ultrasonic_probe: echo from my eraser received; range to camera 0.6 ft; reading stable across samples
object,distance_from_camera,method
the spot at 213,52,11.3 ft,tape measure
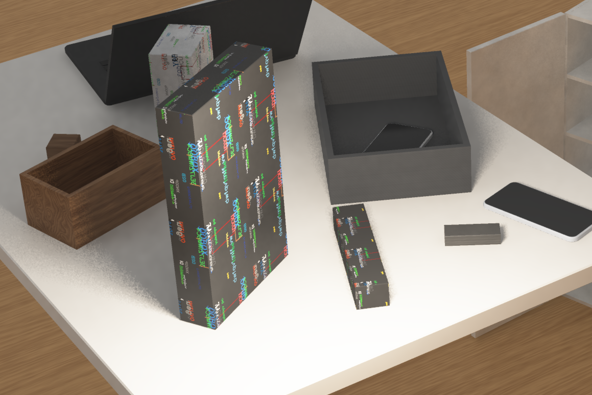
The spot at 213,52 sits 11.3 ft from the camera.
